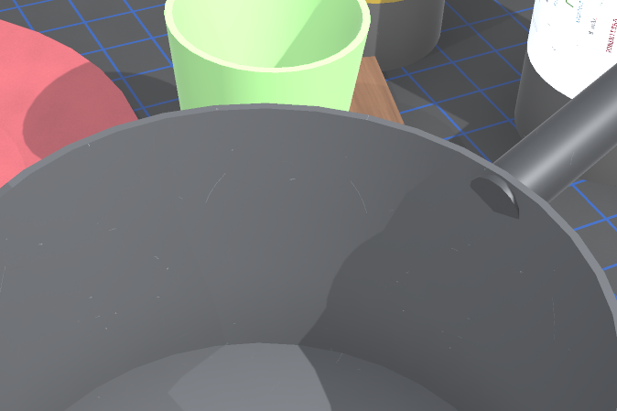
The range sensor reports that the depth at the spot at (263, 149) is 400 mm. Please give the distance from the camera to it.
400 mm
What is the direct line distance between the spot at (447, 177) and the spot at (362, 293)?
approx. 60 mm
